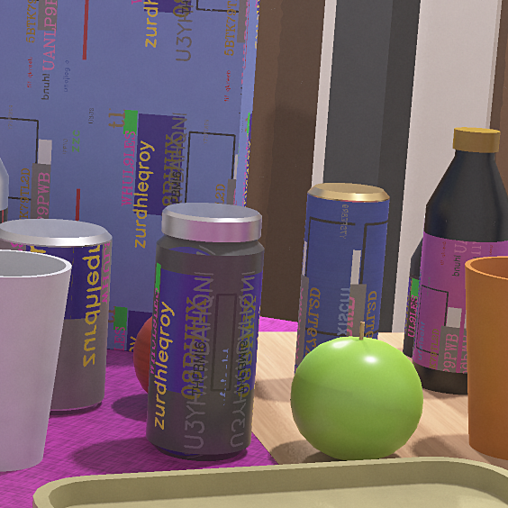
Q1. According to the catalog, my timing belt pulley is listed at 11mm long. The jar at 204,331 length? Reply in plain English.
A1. Approximately 145mm.

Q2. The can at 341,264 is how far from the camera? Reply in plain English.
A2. Looks like 1054mm.

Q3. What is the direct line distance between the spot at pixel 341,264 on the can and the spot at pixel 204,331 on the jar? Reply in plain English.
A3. Roughly 181mm in a straight line.

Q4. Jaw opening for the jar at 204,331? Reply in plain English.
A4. Around 60mm, I'd say.

